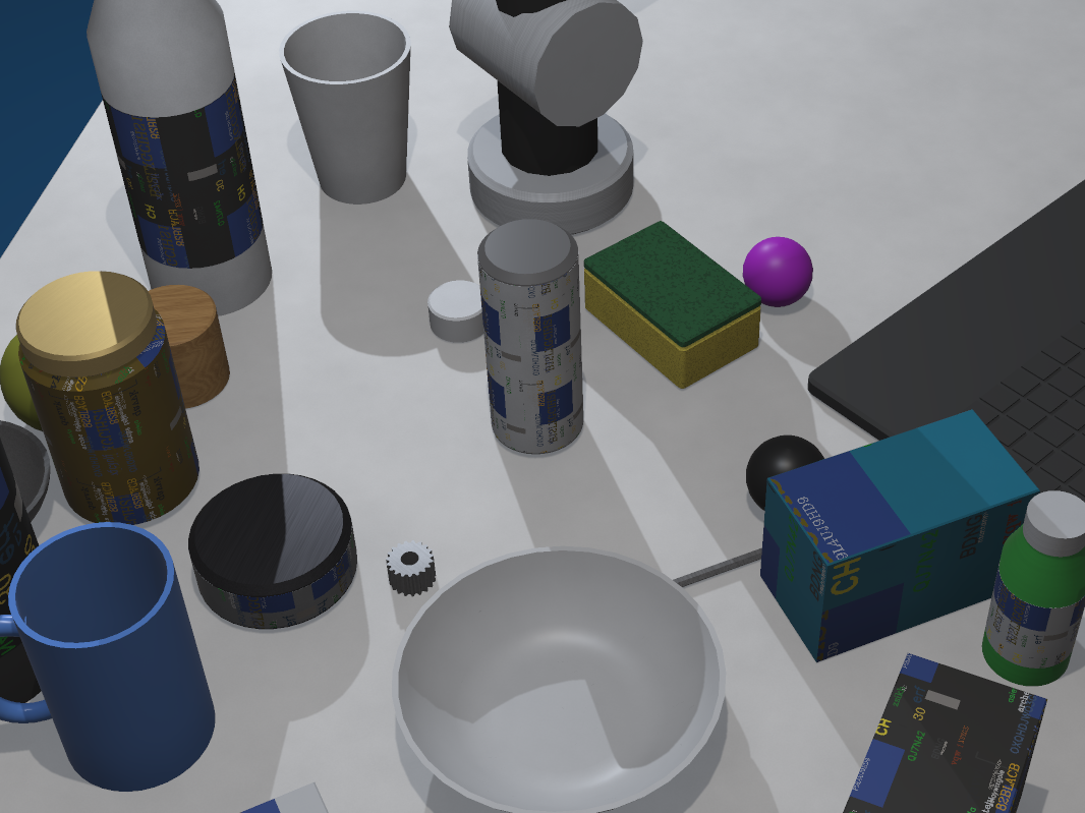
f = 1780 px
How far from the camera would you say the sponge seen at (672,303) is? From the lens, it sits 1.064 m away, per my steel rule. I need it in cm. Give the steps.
Distance from the camera ≈ 106.4 cm (as stated)
No estimate is needed, so the answer is 106.4 cm.
